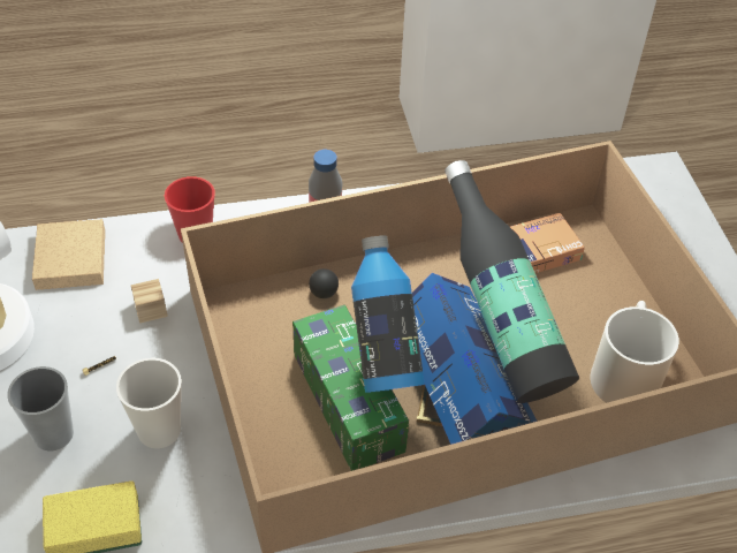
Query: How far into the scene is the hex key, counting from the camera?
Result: 1.26 meters
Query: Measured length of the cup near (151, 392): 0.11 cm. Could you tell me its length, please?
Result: About 0.11 meters, going by the photo. Is 0.11 cm a typo?
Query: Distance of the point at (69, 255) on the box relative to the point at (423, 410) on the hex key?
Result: 0.52 meters
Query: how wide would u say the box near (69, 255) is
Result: 0.09 meters
